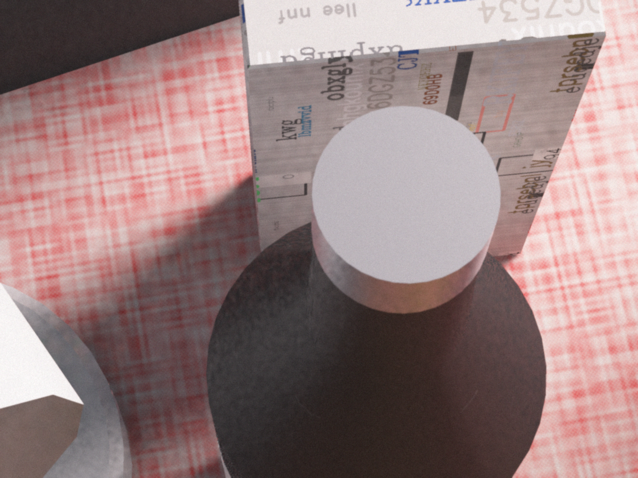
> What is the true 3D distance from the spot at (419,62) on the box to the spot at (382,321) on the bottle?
5.7 inches.
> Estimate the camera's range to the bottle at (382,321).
11.4 inches.
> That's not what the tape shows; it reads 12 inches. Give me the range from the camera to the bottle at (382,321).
12 inches.
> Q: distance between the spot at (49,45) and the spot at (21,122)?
1.4 inches.
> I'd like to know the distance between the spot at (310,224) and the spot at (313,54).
2.2 inches.
